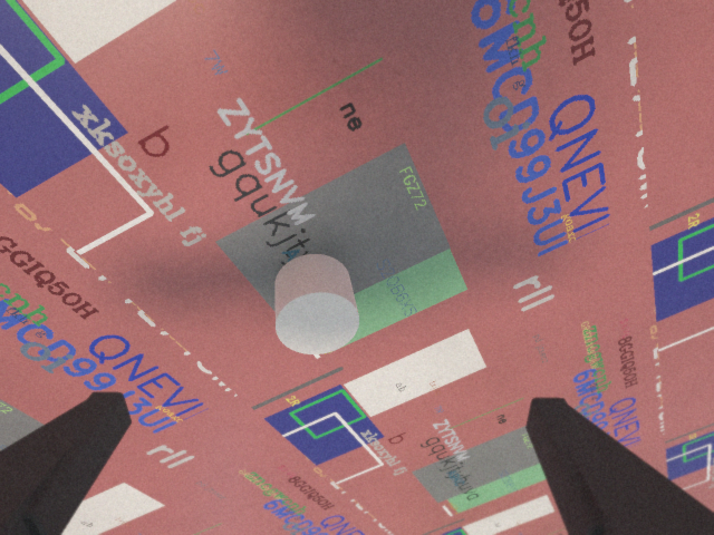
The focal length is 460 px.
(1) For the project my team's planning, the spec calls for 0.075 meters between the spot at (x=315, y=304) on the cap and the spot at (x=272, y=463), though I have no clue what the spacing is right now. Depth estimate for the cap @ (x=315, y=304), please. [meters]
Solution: 0.144
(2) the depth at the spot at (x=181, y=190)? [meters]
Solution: 0.138
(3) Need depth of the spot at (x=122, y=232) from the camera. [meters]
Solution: 0.143
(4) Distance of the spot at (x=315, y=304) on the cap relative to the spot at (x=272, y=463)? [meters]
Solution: 0.125
